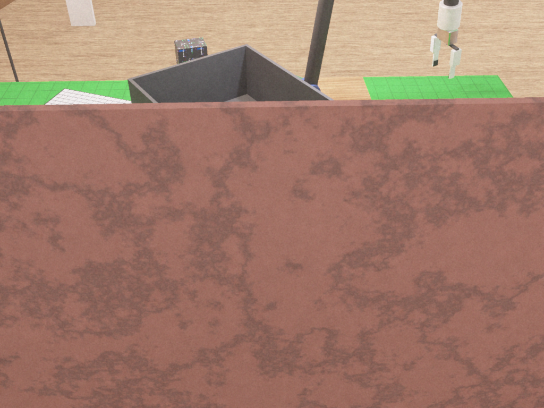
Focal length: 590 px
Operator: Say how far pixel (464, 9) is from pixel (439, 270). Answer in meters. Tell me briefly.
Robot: About 3.28 metres apart.
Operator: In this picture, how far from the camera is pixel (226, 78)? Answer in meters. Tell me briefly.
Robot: 1.83 metres, roughly.
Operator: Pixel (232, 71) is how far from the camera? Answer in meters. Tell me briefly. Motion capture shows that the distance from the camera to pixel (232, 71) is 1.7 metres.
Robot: Depth: 1.7 metres.
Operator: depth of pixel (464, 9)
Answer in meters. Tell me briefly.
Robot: The camera is 3.76 metres from pixel (464, 9).
